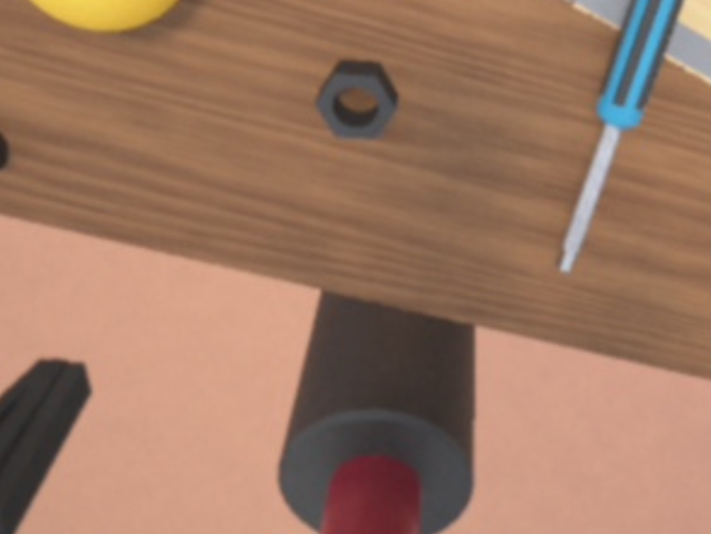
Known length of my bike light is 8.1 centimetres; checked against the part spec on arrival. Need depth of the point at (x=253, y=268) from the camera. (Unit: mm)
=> Roughly 409 mm.
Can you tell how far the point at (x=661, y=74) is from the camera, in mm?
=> Roughly 336 mm.
